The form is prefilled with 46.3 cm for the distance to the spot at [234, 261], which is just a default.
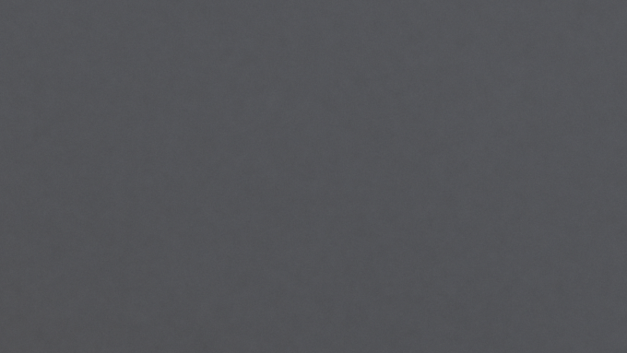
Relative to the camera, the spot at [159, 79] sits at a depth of 46.5 cm.
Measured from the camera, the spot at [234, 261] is 47.9 cm away.
